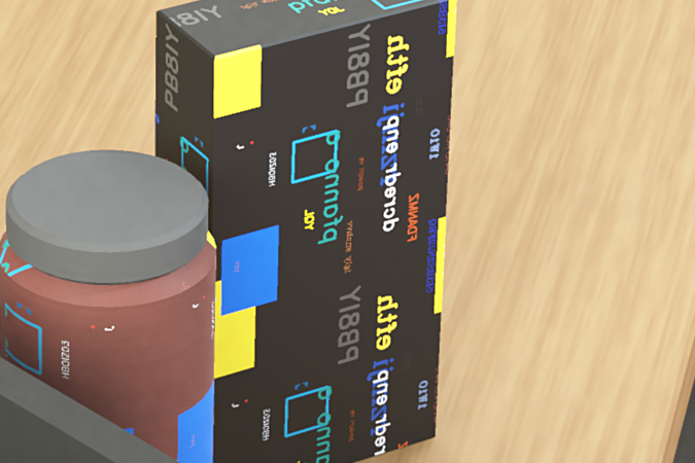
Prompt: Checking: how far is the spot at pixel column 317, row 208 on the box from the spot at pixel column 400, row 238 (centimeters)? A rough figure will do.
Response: About 4 centimeters apart.

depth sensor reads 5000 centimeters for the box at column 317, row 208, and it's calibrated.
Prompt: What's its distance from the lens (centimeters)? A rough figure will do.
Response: About 140 centimeters, going by the photo. Is 5000 centimeters a typo?

